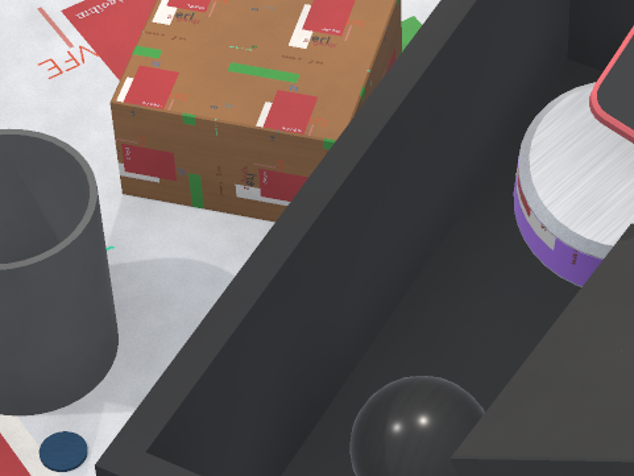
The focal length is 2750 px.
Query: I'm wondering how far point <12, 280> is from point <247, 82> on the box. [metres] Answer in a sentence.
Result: Going straight from point <247, 82> on the box to point <12, 280> covers 0.159 meters.
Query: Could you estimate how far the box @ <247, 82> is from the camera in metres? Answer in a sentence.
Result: Measured from the camera, the box @ <247, 82> is 1.18 meters away.
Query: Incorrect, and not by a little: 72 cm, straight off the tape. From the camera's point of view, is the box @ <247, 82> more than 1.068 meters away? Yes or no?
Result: no
